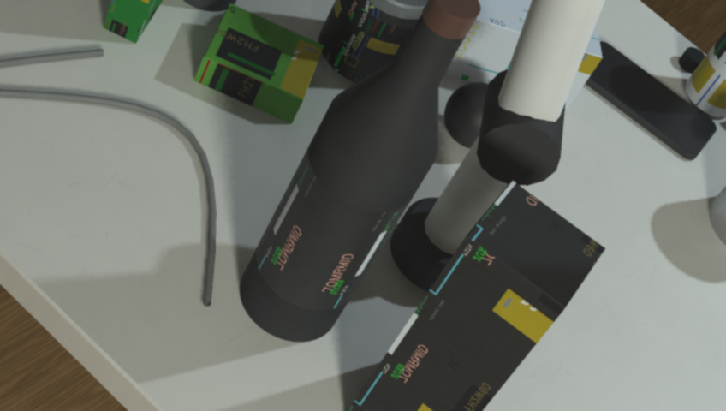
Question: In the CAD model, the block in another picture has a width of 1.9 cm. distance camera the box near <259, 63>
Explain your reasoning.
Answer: True size ≈ 8.5 cm
Edges: (210, 41), (308, 84)
Apparent size = √((308 − 210)² + (84 − 41)²) = 107 px
Focal length ≈ 1420 px
Depth = focal length × true size / apparent size = 1420 × 8.5 / 107 = 112.8 cm
